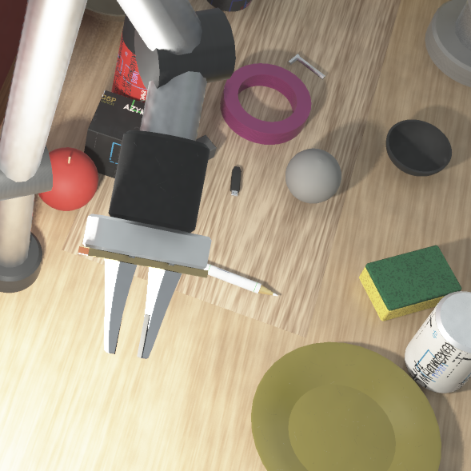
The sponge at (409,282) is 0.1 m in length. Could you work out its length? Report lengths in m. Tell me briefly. It's 0.1 m long.
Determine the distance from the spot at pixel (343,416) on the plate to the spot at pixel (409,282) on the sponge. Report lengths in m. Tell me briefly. Straight line: 0.2 m.
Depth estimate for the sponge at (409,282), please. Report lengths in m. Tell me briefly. The depth is 1.3 m.
